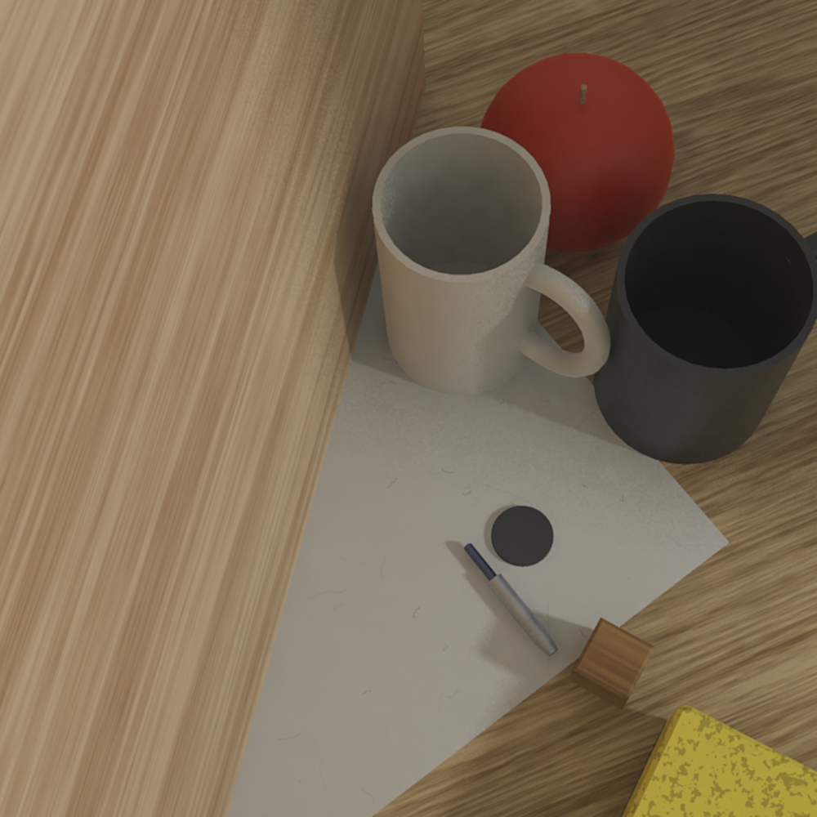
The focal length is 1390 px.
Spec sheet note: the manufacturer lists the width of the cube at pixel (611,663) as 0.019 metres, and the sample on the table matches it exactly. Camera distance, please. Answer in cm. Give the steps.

True size = 1.9 cm (from the question)
Endpoints: (584, 648), (638, 678)
Apparent size = √((638 - 584)² + (678 - 648)²) = 62 px
Depth = focal length · true size / apparent size = 1390 · 1.9 / 62 = 42.6 cm
